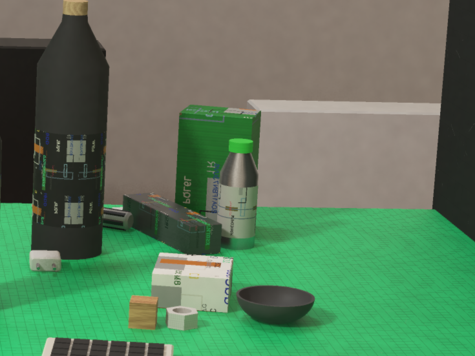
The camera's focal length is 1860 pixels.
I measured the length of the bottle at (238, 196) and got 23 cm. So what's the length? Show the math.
Real span = 23.0 cm (your figure)
Answer: 23.0 cm
